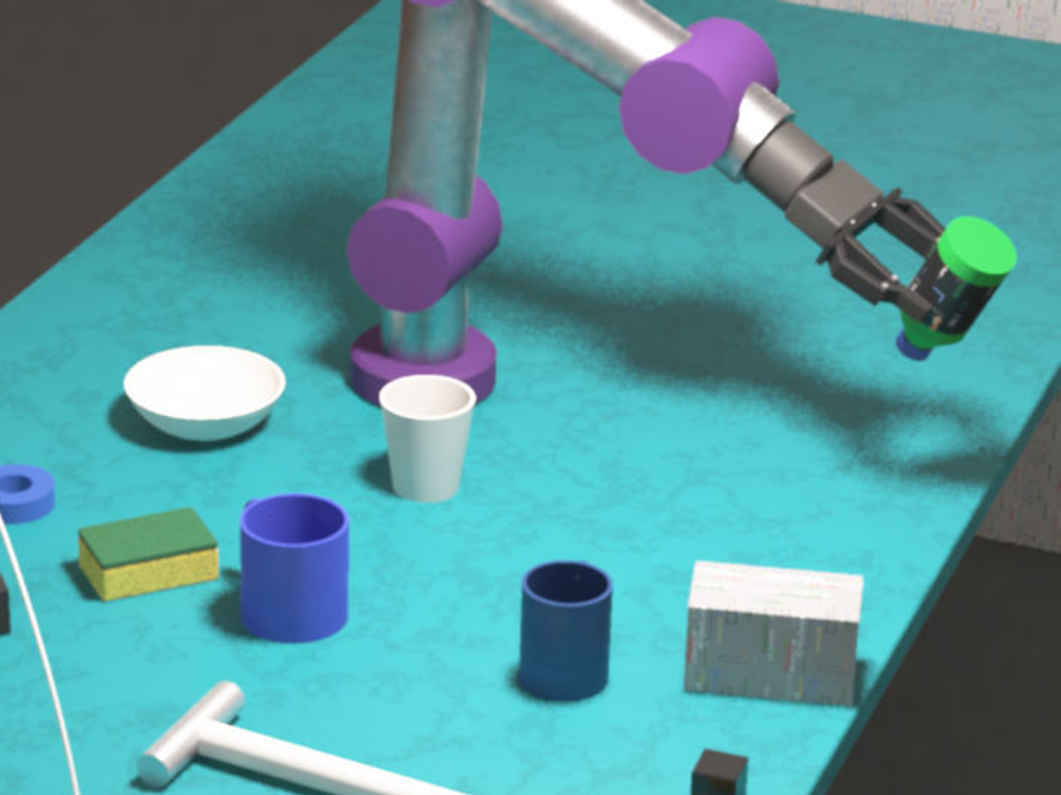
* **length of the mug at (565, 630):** 0.1 metres
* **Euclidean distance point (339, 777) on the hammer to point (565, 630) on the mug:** 0.2 metres
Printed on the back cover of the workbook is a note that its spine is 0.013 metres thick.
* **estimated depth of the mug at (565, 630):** 2.5 metres
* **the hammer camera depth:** 2.4 metres
